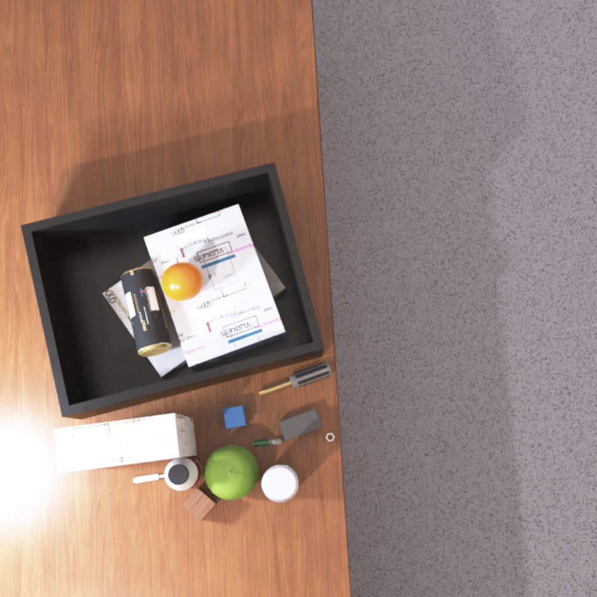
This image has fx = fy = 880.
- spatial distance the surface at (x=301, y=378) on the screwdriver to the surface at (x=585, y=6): 136.9 centimetres
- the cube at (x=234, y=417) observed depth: 137.7 centimetres
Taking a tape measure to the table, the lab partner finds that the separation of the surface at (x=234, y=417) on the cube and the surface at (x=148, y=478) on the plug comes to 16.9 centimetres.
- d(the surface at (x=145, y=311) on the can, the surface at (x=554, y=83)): 131.2 centimetres
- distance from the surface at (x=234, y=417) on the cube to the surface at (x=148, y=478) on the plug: 16.9 centimetres
